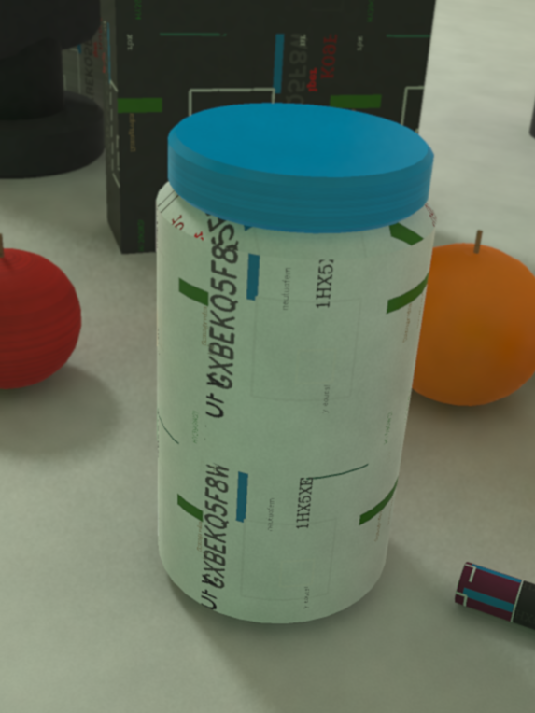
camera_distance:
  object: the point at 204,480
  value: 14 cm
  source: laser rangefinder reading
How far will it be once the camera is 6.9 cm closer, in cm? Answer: 7.1 cm.
